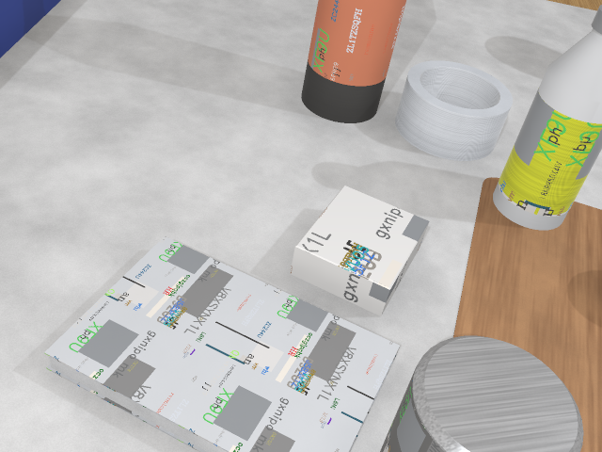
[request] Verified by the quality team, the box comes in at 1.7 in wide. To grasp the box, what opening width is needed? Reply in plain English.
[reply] The physical width of the box comes out to 1.7 in.
